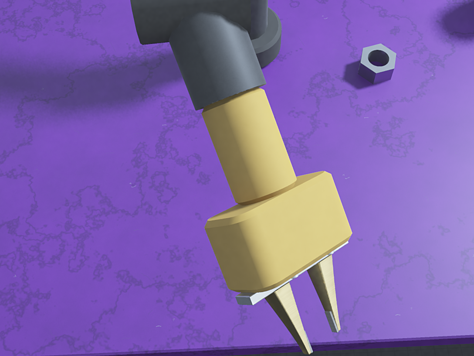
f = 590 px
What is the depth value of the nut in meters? 0.689 m
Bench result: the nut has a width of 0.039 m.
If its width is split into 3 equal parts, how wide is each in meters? 0.013 m
